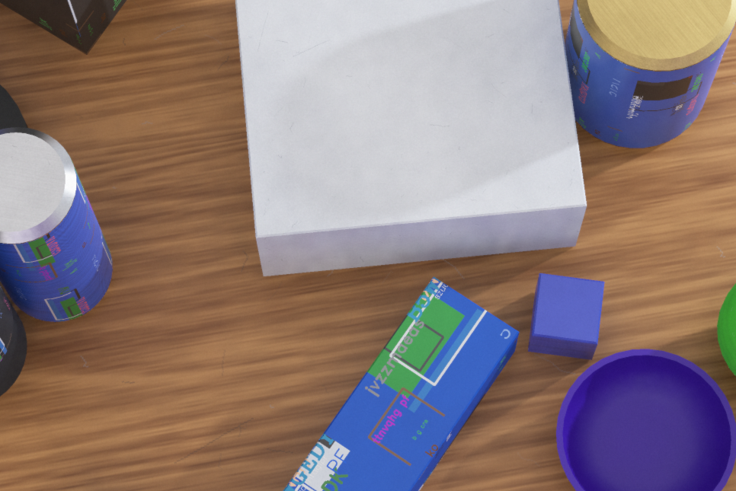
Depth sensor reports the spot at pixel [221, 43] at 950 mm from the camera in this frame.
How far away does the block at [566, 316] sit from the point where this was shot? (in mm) Depth: 882 mm.
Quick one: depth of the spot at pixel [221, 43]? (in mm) The depth is 950 mm.
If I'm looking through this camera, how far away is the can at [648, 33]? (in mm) The depth is 844 mm.
